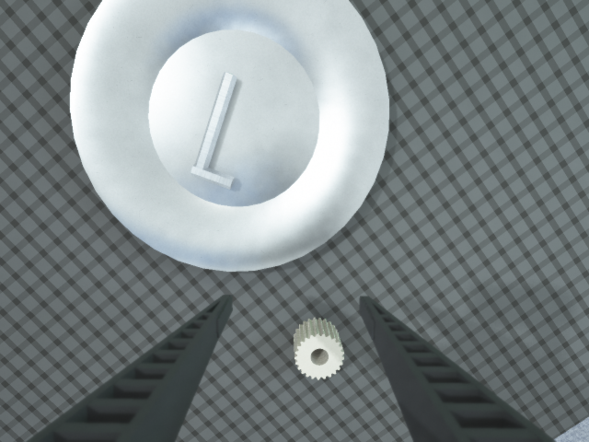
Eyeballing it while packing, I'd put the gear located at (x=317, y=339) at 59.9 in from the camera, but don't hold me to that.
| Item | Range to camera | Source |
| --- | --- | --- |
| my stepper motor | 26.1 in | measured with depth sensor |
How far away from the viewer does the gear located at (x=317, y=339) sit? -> 8 in
